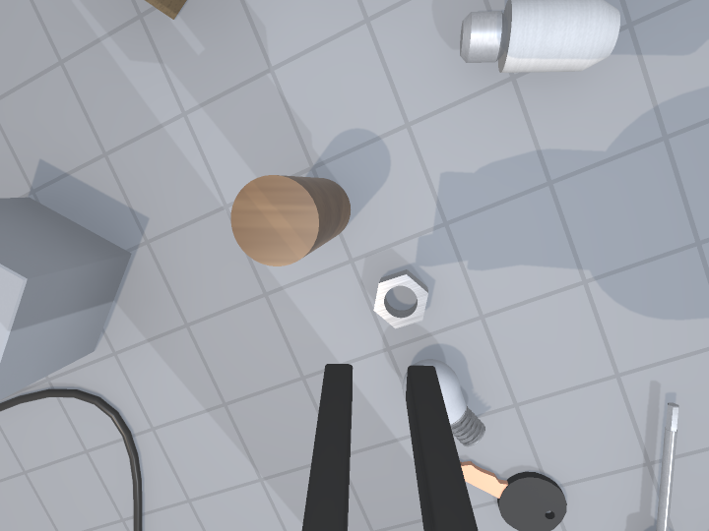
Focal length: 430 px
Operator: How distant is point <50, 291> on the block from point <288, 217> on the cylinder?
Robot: ~10 cm.
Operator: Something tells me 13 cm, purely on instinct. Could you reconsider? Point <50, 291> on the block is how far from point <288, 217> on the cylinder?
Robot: ~10 cm.
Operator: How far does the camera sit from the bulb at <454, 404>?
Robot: ~16 cm.
